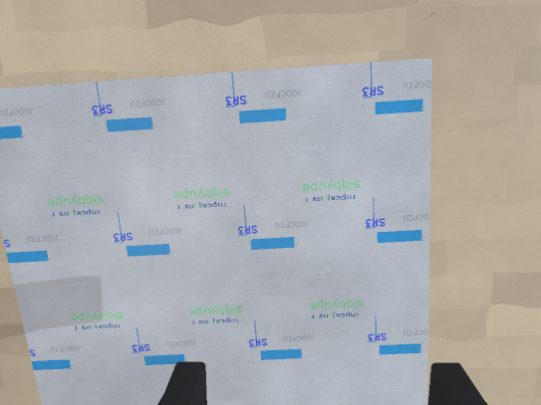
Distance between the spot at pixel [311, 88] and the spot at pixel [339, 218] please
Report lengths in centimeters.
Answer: 6.3
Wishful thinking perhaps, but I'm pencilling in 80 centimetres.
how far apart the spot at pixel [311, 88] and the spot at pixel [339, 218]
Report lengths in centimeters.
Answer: 6.3
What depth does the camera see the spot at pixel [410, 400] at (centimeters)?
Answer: 25.7
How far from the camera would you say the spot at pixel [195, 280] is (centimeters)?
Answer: 24.5
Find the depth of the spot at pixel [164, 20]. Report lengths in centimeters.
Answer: 21.5
